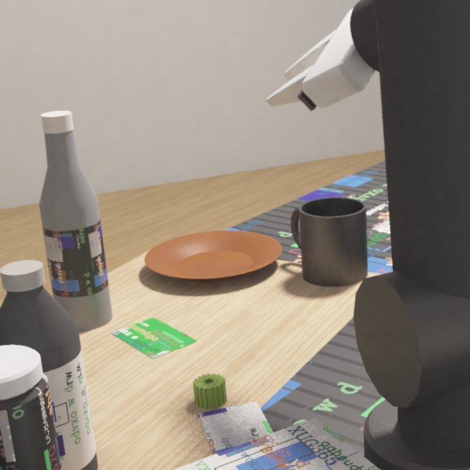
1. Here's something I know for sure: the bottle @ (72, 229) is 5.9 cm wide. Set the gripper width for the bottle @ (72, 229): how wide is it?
5.9 cm
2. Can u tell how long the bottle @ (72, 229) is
23.5 cm
